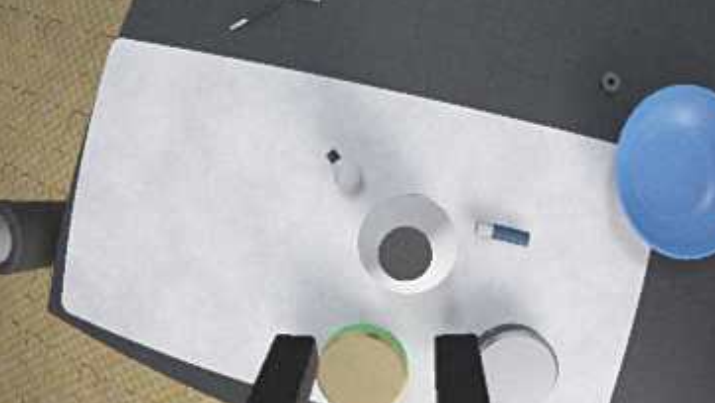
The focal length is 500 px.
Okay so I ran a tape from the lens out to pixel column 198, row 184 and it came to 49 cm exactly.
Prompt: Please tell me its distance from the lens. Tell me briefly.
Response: The camera is 49 cm from pixel column 198, row 184.

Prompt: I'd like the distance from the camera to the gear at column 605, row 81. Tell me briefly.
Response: The camera is 43.2 cm from the gear at column 605, row 81.

